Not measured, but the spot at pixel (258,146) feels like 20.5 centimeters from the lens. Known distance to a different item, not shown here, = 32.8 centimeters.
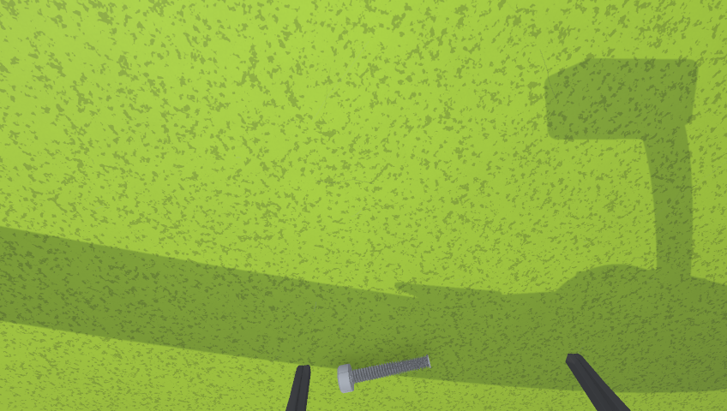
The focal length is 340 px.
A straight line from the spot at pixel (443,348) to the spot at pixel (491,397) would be 6.9 centimeters long.
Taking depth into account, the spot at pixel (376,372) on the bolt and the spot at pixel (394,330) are 2.8 centimeters apart.
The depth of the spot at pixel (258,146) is 13.9 centimeters.
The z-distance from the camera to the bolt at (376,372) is 20.1 centimeters.
